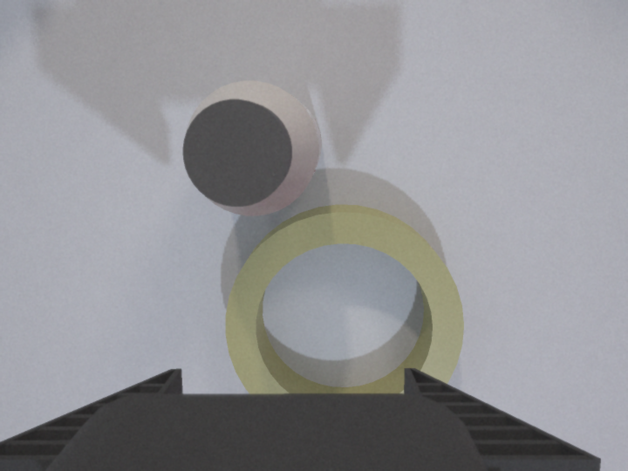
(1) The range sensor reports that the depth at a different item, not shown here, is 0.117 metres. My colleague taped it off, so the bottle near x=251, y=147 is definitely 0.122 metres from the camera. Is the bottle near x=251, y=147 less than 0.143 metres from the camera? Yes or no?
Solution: yes
